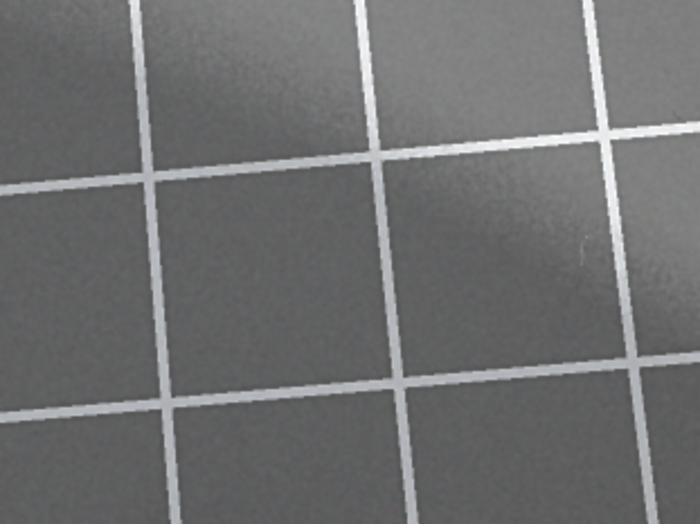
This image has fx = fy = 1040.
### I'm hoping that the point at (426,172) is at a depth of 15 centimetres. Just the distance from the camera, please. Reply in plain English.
Roughly 22.3 centimetres.

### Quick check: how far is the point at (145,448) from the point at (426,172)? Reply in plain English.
roughly 8.2 centimetres

